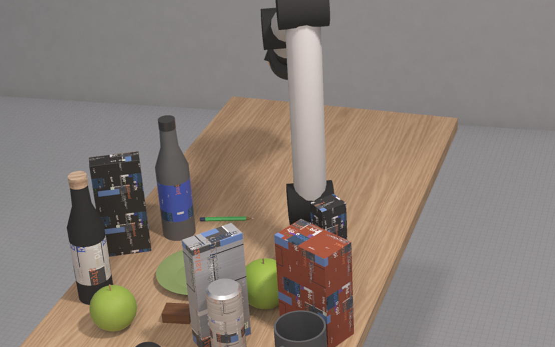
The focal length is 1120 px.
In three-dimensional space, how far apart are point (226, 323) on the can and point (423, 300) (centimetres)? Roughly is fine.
About 177 cm.

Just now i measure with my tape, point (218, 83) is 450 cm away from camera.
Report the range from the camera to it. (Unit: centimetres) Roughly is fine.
450 cm.

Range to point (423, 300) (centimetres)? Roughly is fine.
About 334 cm.

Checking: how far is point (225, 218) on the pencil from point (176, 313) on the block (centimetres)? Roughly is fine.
About 31 cm.

